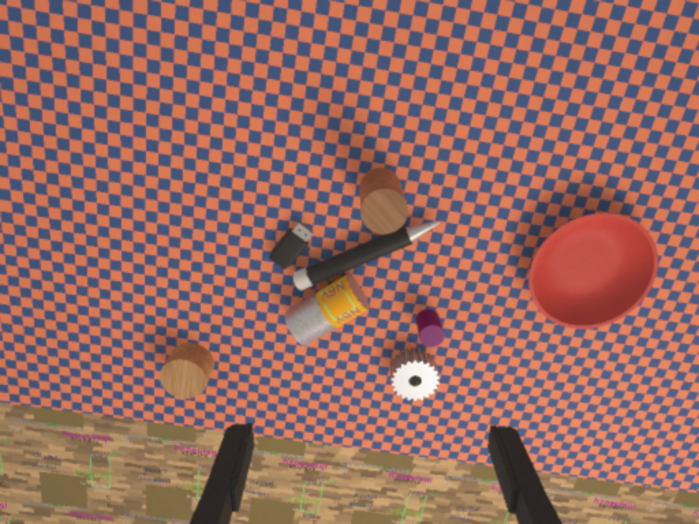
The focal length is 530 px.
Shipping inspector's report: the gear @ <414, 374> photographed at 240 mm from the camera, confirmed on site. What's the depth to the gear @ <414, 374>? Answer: 240 mm.
